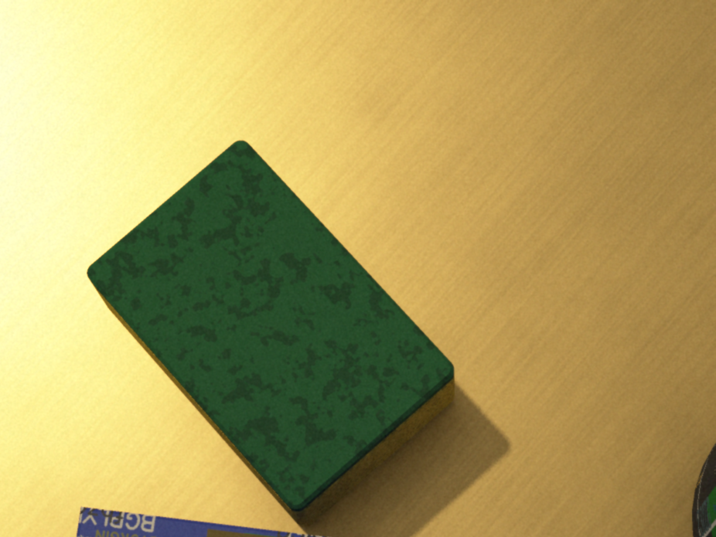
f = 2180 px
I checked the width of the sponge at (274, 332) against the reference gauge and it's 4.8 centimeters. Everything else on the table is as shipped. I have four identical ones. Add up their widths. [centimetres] 19.2 centimeters.
